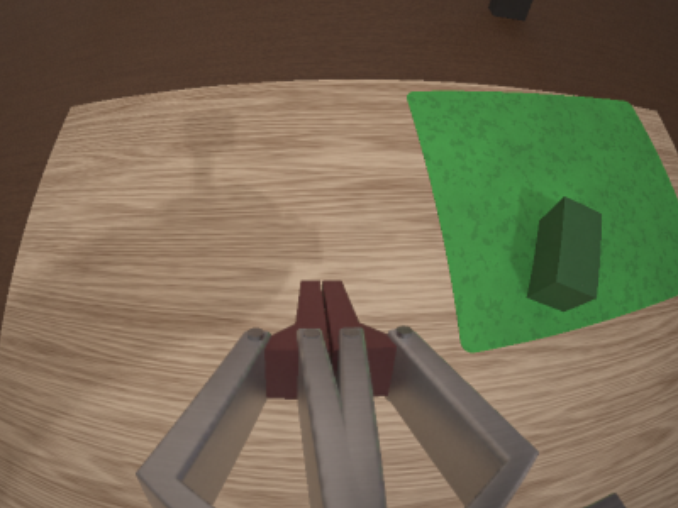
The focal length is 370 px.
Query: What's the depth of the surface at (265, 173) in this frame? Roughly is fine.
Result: 28 cm
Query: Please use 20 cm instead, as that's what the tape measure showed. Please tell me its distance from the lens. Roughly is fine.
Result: 20 cm
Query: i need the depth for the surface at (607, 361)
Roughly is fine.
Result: 17 cm
